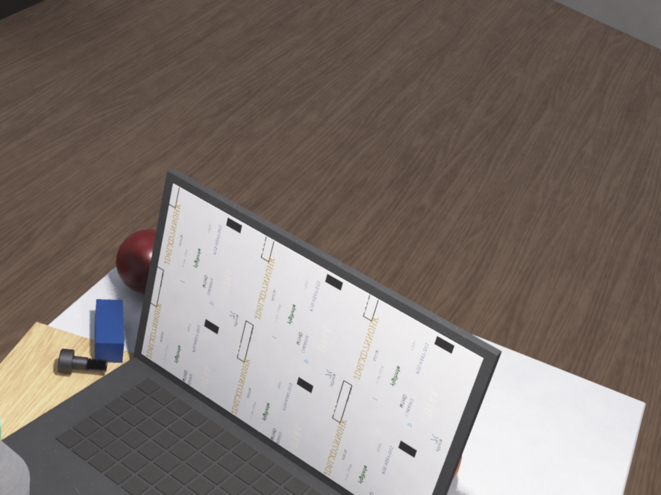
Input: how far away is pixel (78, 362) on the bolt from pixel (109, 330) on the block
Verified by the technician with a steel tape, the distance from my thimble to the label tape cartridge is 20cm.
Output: The direct distance between pixel (109, 330) on the block and pixel (78, 362) on the bolt works out to 4.7cm.
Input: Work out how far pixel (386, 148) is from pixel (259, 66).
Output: A straight line from pixel (386, 148) to pixel (259, 66) would be 52cm long.
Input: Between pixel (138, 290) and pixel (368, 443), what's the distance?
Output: From pixel (138, 290) to pixel (368, 443) it is 32.8cm.
